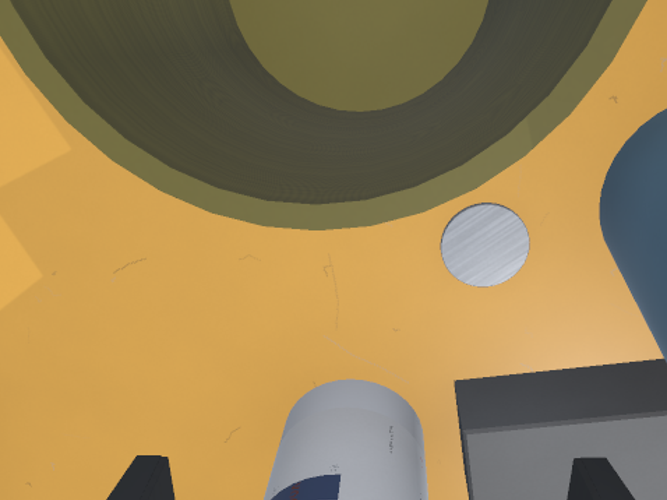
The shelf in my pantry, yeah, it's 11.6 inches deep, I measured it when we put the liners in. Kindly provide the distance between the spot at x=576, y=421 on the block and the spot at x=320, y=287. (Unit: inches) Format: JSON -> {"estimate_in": 3.1}
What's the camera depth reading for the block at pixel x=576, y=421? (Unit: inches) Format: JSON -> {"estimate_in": 5.8}
